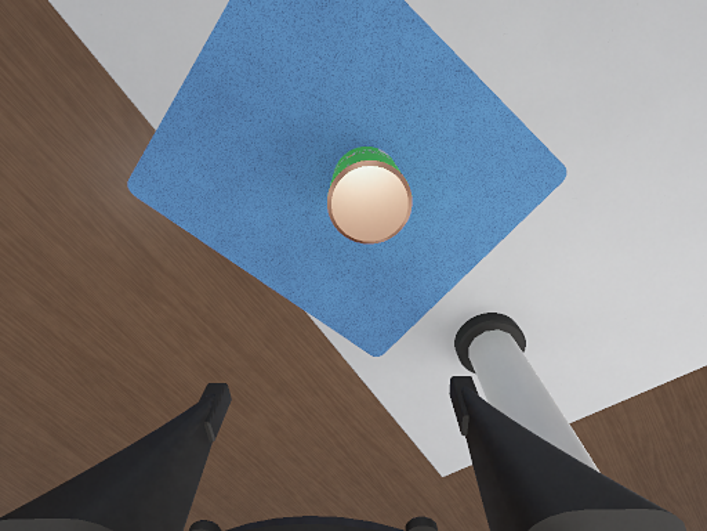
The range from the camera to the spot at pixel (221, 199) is 426mm.
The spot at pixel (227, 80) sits 376mm from the camera.
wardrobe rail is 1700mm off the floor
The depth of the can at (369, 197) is 314mm.
